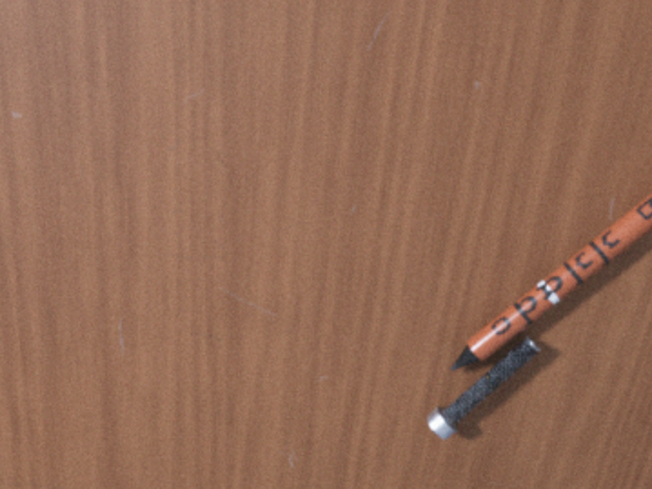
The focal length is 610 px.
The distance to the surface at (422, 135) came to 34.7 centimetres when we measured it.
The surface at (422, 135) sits 34.7 centimetres from the camera.
